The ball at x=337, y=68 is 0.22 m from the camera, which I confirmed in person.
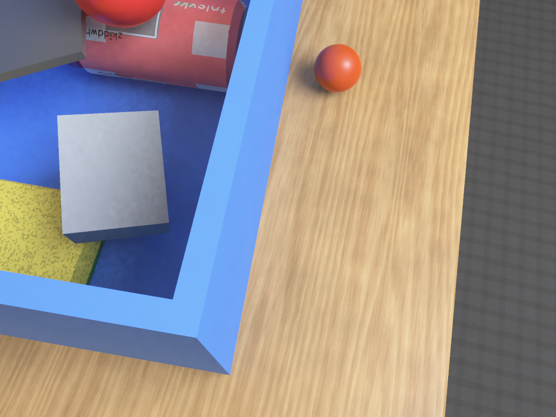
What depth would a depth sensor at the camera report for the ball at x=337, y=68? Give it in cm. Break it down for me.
Depth ≈ 22.0 cm (as stated)
So the depth is 22.0 cm.
